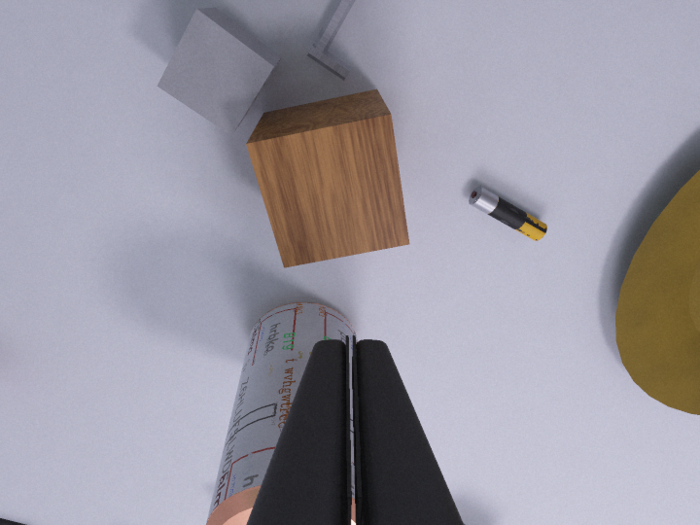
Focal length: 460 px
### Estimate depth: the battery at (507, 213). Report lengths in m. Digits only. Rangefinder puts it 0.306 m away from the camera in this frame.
0.306

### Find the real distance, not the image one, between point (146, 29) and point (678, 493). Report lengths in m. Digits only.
0.648

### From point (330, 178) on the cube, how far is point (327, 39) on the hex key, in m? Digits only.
0.086

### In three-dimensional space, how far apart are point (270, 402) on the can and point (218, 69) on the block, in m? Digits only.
0.18

